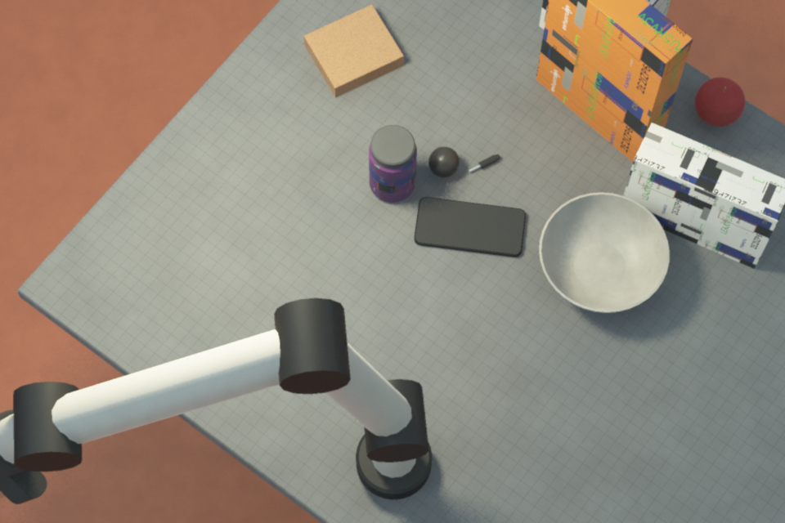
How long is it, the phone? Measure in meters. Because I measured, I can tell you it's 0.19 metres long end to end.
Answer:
0.19 metres
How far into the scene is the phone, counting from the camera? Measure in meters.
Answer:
3.16 metres
